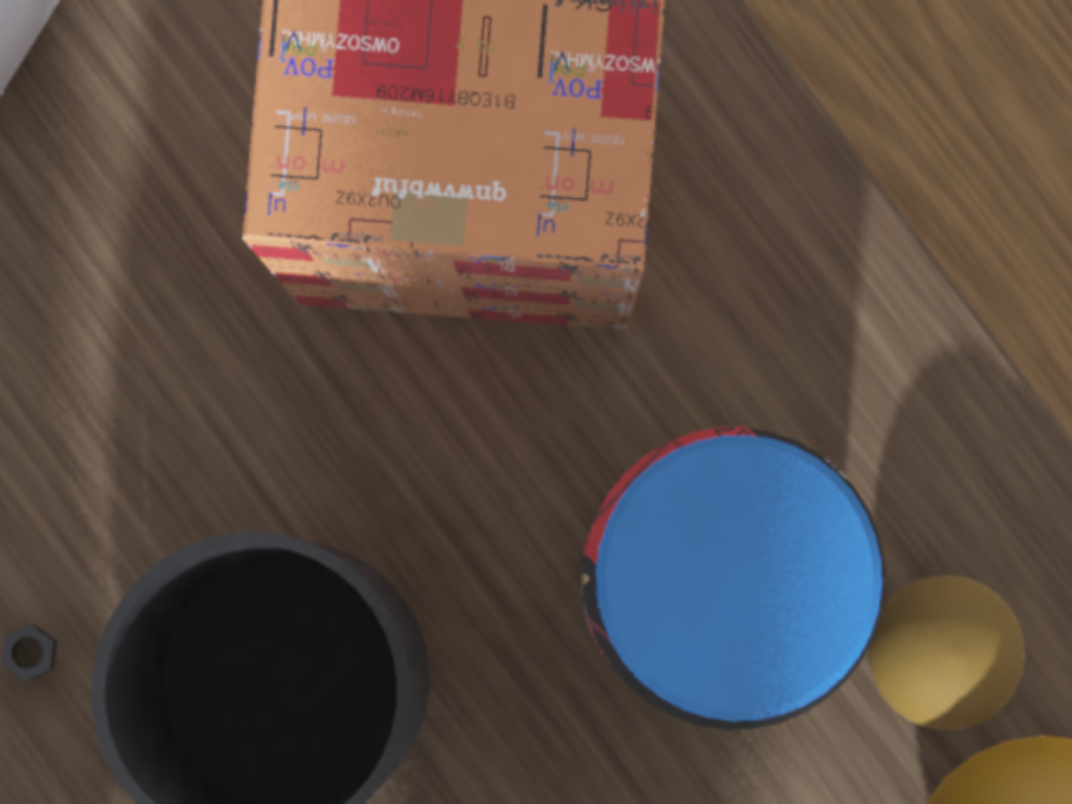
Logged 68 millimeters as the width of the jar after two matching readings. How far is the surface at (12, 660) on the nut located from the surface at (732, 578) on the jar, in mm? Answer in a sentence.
It comes to 229 millimeters.
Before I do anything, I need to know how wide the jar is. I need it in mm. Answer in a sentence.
That's given as 68 millimeters.
